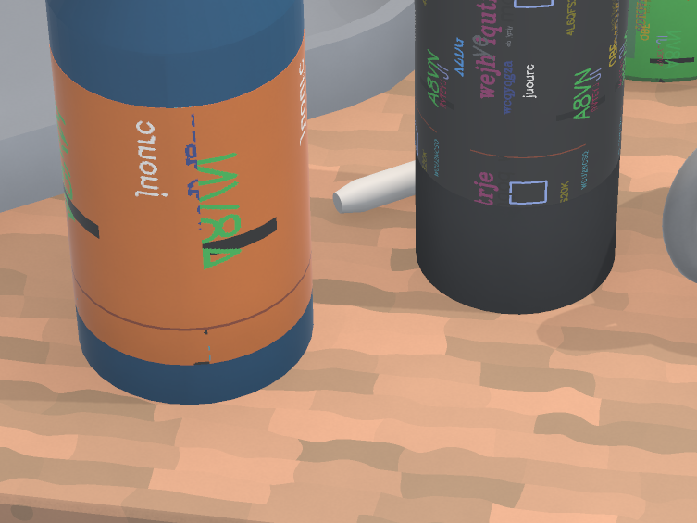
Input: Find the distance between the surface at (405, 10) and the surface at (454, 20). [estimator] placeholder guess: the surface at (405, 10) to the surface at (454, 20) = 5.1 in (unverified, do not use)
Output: ~5.3 in
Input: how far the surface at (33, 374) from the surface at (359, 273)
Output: ~4.1 in
